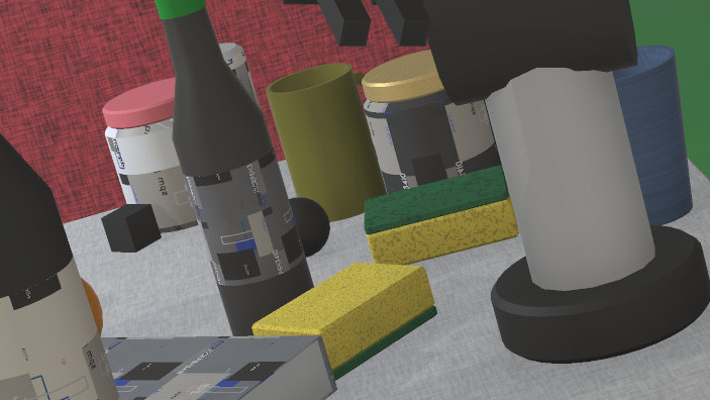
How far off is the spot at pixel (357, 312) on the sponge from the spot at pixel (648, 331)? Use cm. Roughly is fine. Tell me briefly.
Straight line: 19 cm.

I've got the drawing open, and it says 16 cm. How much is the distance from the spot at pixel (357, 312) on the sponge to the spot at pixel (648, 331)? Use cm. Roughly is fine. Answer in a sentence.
That's given as 16 cm.

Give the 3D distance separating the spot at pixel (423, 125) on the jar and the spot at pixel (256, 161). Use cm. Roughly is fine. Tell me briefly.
Straight line: 18 cm.

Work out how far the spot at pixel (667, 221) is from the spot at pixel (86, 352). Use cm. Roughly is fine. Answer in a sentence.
I get 37 cm.

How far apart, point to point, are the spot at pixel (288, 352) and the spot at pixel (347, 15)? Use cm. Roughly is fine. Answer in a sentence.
It comes to 42 cm.

